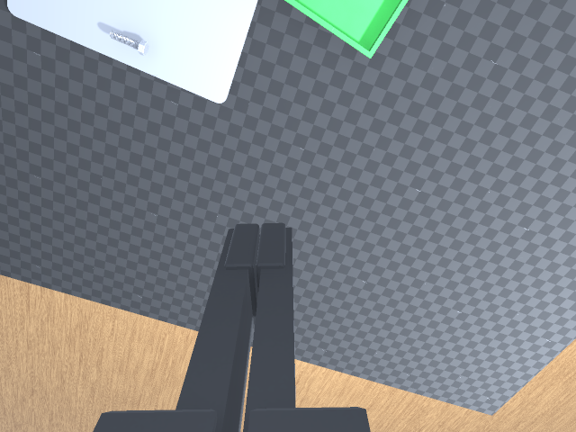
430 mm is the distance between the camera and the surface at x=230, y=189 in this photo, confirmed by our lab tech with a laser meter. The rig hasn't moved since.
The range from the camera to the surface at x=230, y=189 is 430 mm.
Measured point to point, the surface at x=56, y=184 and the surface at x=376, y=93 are 405 mm apart.
